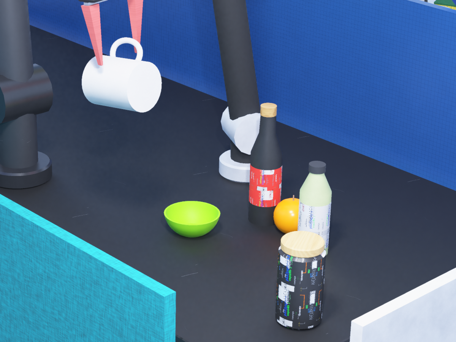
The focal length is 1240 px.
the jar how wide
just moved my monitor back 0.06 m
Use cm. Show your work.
Distance ≈ 197.5 cm
Opposite edges: (277, 279), (324, 281)
Apparent size = √((324 - 277)² + (281 - 279)²) = 47 px
Actual size = distance · apparent size / focal length = 197.5 · 47 / 1240 = 7.5 cm
